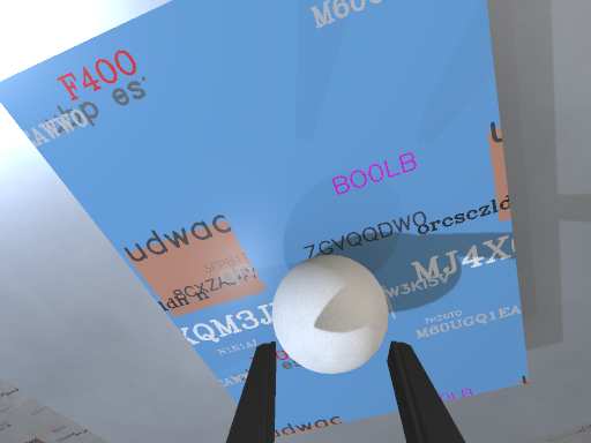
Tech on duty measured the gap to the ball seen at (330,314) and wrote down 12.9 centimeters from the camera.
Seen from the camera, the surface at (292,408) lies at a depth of 22 centimeters.
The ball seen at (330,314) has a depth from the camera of 12.9 centimeters.
